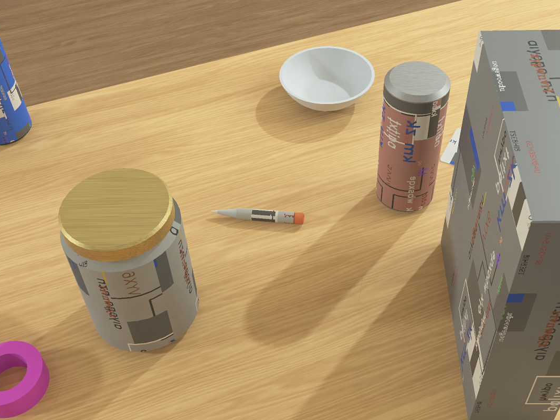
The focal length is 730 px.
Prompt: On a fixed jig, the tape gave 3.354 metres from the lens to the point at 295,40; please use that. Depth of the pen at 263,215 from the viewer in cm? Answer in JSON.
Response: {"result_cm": 89.4}

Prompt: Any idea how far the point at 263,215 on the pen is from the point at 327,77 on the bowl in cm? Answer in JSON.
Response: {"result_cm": 29.7}

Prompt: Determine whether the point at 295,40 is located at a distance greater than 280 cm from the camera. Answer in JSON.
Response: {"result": true}

